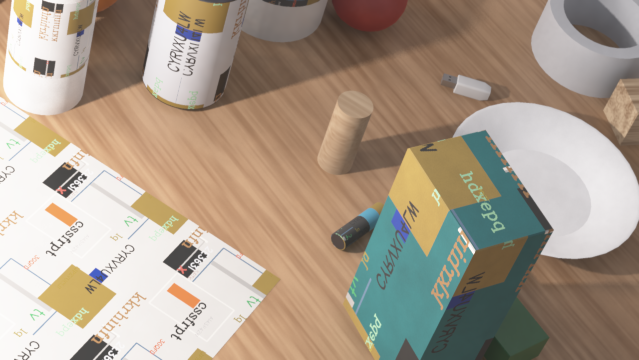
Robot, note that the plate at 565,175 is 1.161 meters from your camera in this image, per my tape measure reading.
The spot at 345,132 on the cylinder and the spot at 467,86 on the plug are 0.153 meters apart.
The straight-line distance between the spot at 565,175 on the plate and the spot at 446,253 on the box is 0.287 meters.
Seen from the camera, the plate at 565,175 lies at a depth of 1.161 meters.
